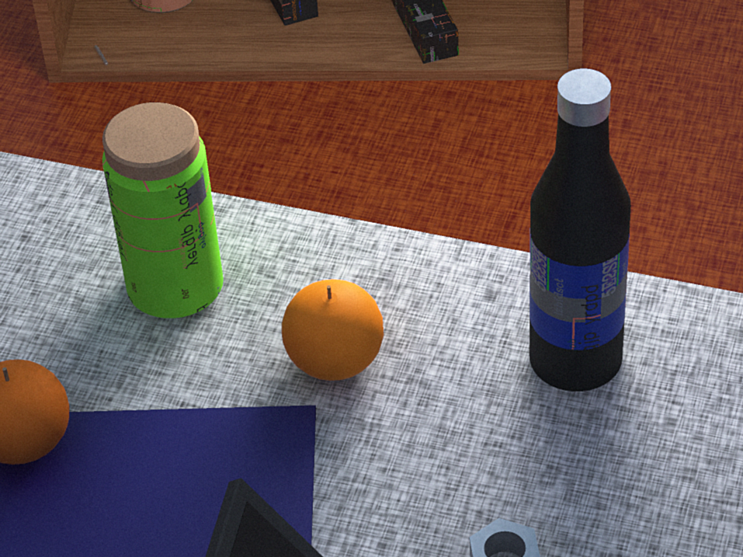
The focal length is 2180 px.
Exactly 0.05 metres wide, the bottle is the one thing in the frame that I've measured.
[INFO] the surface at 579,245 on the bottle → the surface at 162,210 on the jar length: 0.22 metres
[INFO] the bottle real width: 0.05 metres
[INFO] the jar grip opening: 0.05 metres
